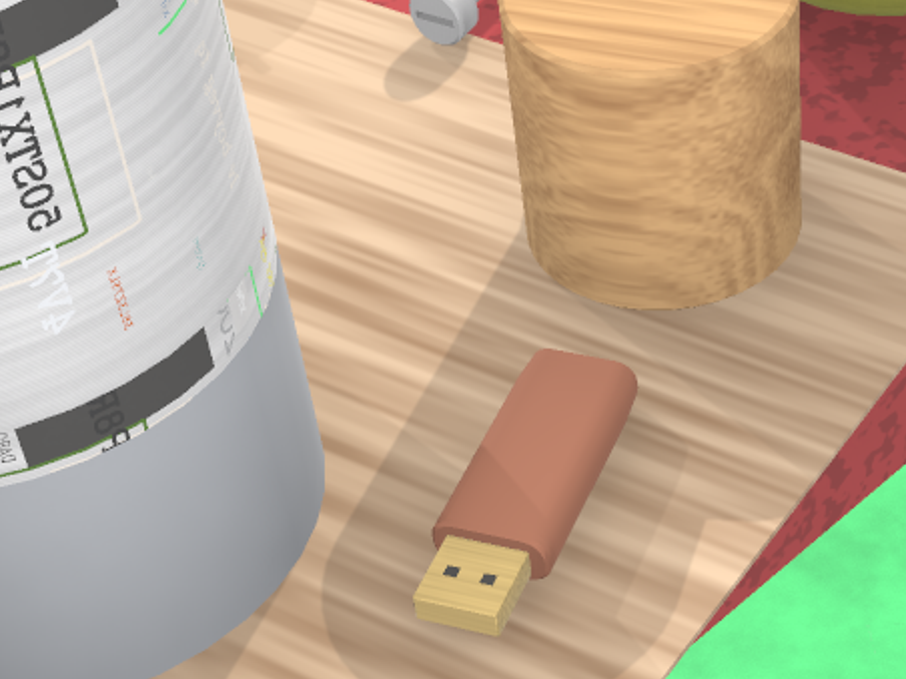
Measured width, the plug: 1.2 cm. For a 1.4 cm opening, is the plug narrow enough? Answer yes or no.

yes

